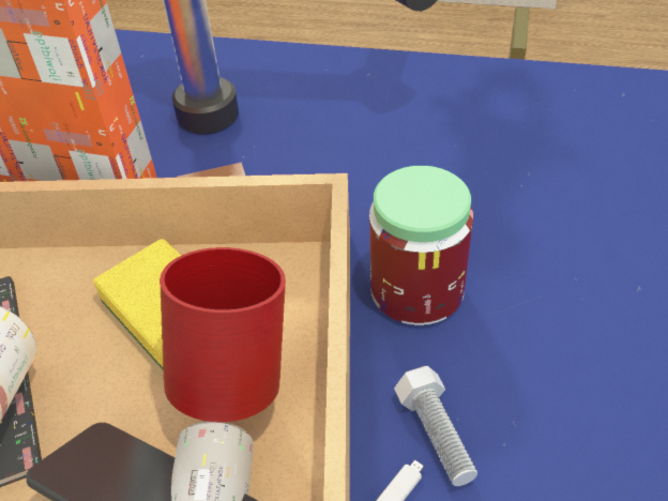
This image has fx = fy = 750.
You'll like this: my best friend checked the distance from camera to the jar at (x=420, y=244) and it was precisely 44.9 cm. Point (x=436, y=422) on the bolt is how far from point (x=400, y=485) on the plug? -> It comes to 4.1 cm.
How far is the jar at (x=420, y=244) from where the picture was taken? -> 44.9 cm from the camera.
